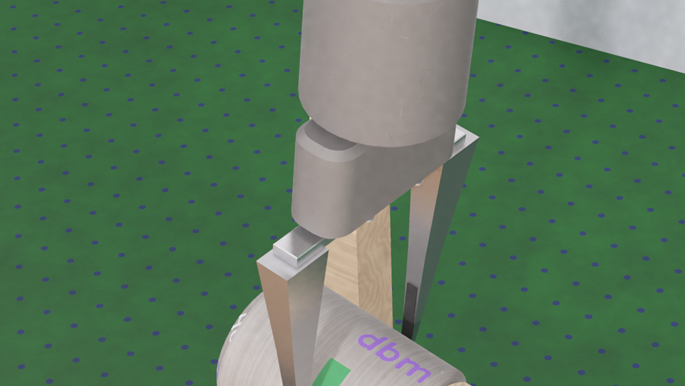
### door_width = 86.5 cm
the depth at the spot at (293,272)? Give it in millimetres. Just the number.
849

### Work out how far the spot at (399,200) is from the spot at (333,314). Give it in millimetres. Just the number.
1887

